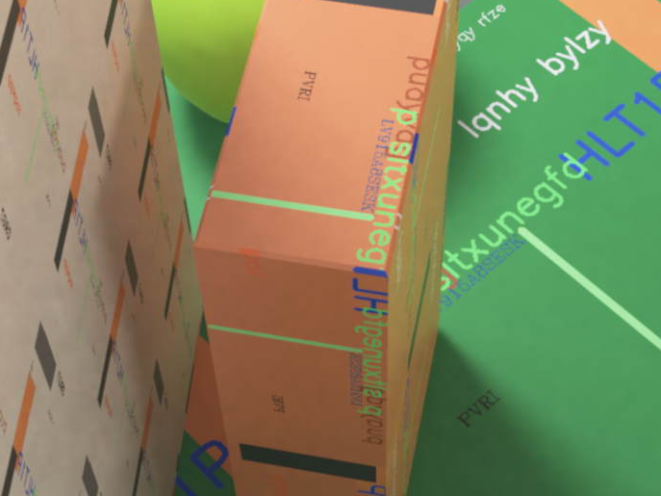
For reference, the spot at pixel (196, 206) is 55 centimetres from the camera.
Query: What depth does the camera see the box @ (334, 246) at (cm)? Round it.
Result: The camera is 32 centimetres from the box @ (334, 246).
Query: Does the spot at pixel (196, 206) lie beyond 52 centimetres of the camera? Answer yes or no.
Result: yes
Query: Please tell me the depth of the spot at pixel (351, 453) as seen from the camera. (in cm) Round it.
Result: The depth is 39 centimetres.
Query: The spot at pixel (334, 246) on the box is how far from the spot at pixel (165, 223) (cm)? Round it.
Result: 13 centimetres
